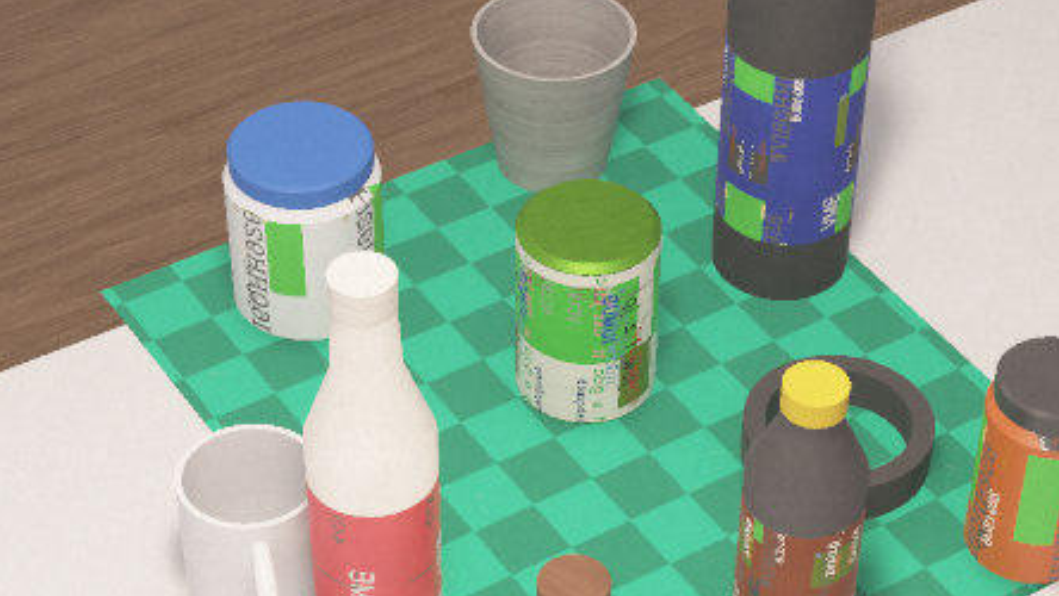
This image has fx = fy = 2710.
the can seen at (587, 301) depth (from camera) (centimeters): 135
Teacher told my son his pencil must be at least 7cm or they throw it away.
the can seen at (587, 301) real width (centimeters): 7
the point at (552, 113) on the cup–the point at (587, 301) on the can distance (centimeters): 18
